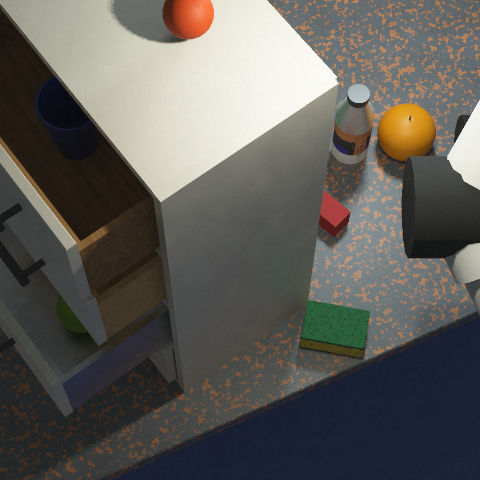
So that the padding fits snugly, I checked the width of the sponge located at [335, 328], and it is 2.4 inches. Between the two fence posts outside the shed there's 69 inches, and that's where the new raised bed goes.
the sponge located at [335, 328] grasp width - 2.4 inches.
